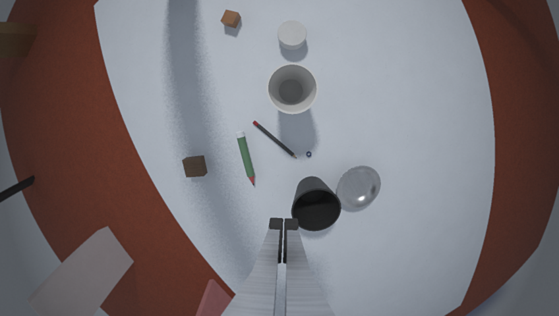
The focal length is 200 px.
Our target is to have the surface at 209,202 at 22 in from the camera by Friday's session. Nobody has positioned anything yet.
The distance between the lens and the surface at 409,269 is 20 in.
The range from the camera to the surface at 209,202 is 17 in.
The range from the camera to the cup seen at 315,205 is 16 in.
